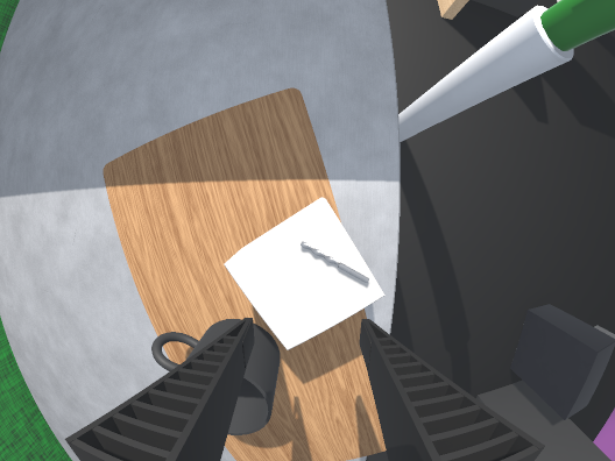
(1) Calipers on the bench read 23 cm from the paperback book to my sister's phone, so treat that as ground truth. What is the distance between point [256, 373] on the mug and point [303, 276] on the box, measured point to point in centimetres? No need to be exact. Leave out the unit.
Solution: 9
